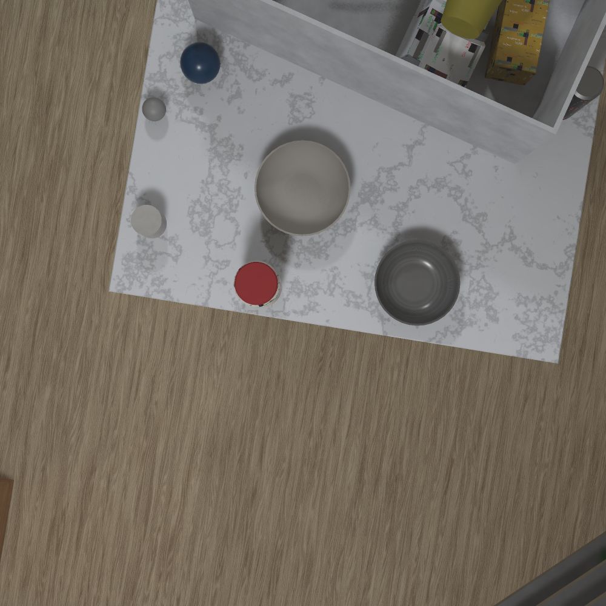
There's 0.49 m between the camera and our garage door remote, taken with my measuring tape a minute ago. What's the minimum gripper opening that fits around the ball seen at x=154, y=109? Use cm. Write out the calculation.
Depth: about 132.2 cm
Endpoints: (142, 109), (165, 109)
Apparent size = 165 - 142 = 23 px
Focal length: about 800 px
Actual size = depth * apparent size / focal length = 132.2 * 23 / 800 = 3.8 cm
